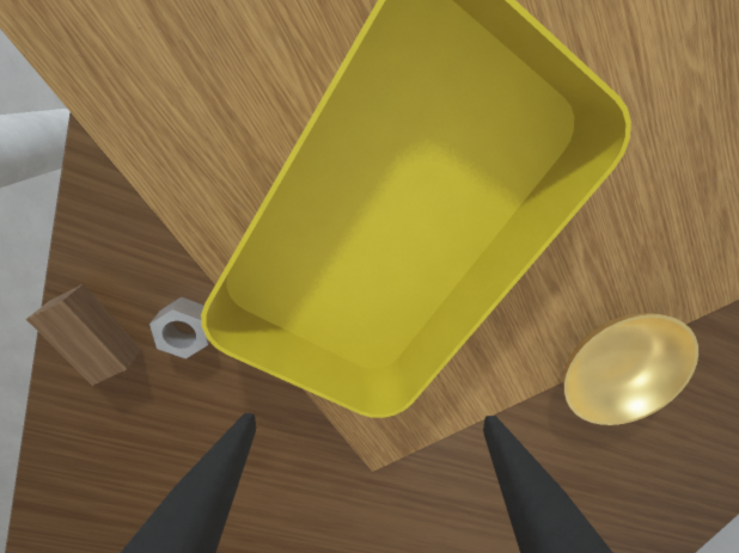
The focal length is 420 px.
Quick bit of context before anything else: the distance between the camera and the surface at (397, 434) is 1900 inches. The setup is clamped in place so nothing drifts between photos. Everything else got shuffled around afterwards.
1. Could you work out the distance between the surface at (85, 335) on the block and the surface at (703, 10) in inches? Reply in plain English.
Approximately 18.7 inches.
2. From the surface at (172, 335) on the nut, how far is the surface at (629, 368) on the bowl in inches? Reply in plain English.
About 15.9 inches apart.
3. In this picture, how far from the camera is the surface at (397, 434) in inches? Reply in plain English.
Roughly 15.9 inches. The 1900 inches figure must have the wrong number or unit.
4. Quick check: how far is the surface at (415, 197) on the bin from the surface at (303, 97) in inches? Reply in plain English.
Somewhere around 4 inches.
